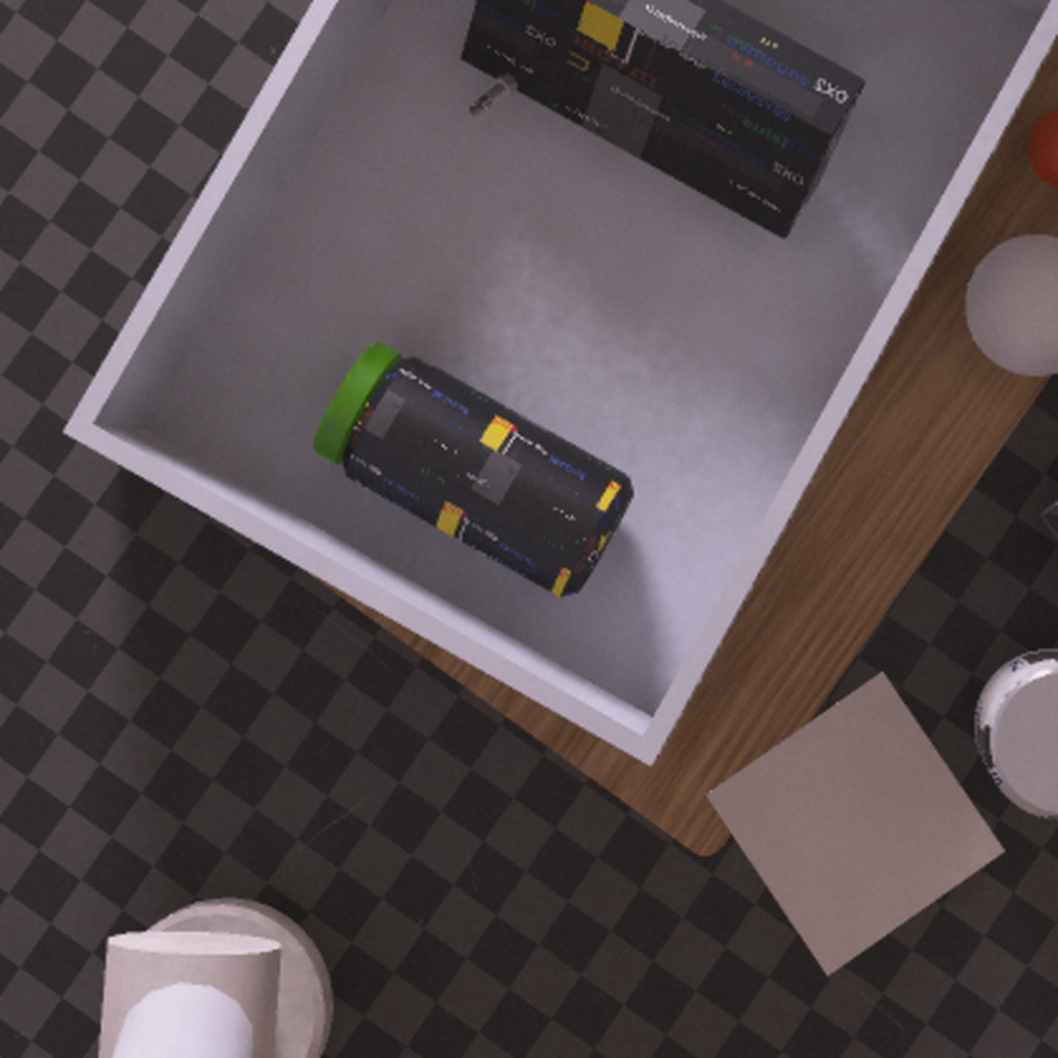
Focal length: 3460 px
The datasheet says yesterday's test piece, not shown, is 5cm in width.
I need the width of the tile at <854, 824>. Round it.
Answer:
~10cm
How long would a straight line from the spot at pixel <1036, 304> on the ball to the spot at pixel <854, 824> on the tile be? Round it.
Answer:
~26cm
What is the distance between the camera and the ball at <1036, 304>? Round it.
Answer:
~160cm
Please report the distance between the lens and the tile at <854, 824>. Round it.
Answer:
~163cm
